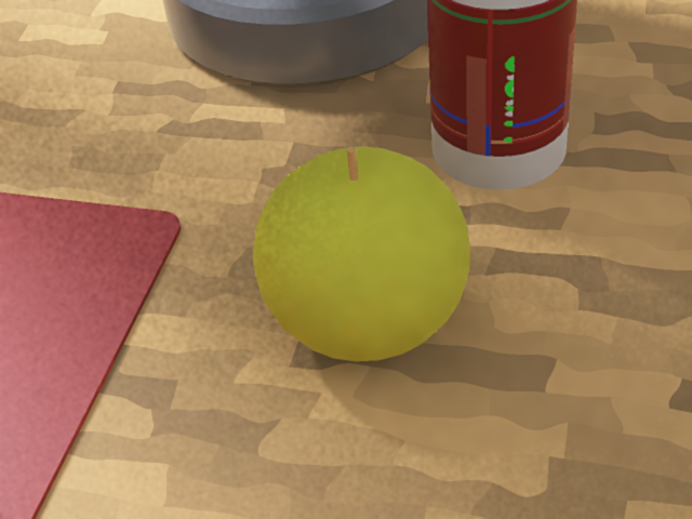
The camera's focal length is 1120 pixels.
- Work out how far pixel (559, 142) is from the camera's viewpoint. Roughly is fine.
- The depth is 39 centimeters.
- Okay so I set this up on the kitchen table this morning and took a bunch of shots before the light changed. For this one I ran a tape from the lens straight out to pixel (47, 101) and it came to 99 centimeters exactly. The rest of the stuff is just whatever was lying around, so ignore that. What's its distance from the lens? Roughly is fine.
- The answer is 99 centimeters.
